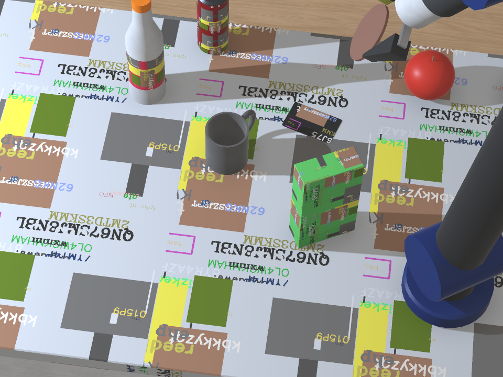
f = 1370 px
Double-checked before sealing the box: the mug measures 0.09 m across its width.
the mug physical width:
0.09 m.
